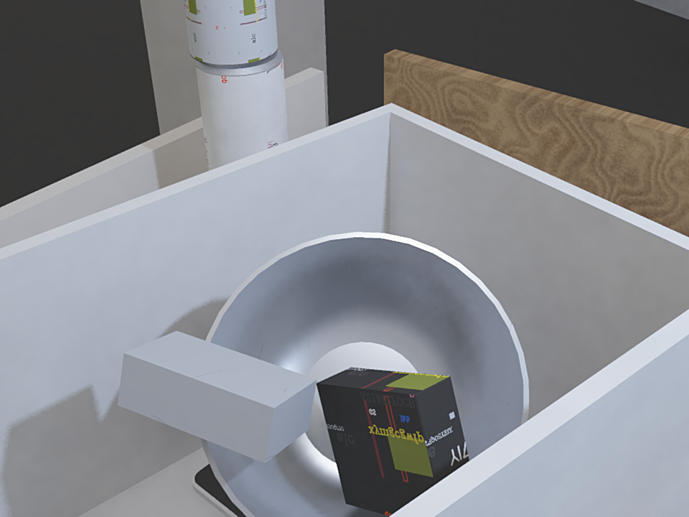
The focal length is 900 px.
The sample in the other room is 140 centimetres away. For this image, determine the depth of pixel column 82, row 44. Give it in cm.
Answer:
356.2
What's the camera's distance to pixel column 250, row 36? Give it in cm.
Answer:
71.9
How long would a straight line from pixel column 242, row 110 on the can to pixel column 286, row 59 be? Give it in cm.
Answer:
86.7
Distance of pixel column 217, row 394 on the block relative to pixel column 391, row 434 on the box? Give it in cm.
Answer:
9.4
